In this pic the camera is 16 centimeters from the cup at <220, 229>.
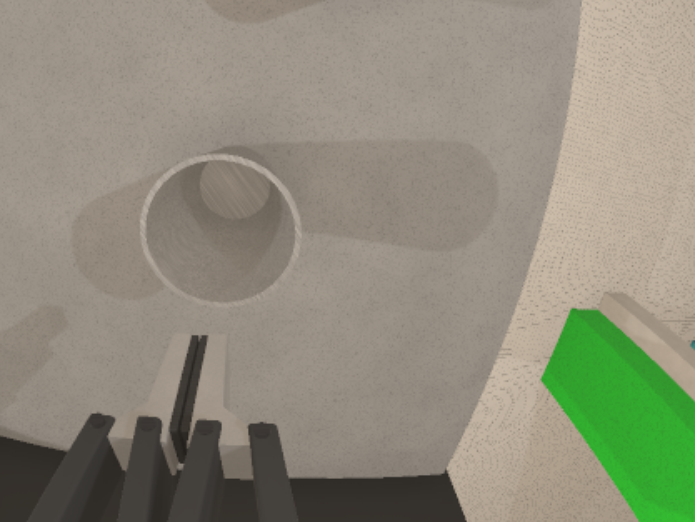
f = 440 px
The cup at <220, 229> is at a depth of 16 centimeters.
